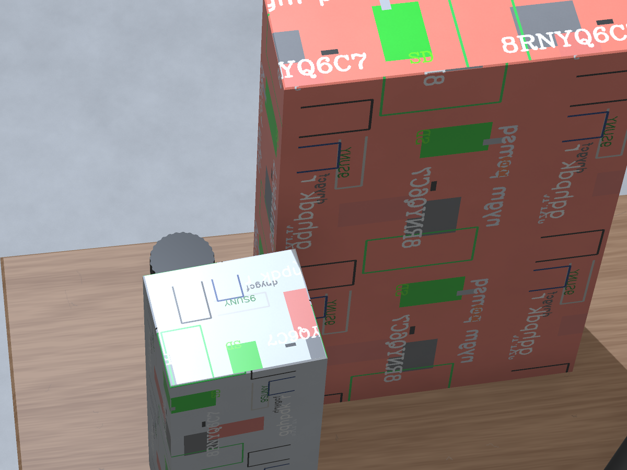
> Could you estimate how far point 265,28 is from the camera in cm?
109.3 centimeters.
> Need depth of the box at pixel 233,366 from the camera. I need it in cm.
108.5 centimeters.
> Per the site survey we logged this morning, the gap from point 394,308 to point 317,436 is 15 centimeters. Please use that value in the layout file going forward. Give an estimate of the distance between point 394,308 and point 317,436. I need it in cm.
15 centimeters.
